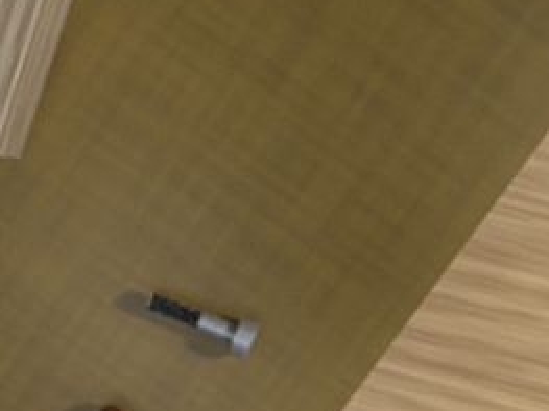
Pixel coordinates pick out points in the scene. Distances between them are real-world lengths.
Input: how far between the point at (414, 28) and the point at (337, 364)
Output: approximately 3.8 in
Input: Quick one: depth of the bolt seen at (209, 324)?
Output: approximately 8.9 in
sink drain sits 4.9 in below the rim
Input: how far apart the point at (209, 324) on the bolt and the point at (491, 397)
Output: approximately 3.3 in
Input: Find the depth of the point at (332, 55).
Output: approximately 9.1 in
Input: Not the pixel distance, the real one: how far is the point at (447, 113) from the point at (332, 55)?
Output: approximately 1.4 in
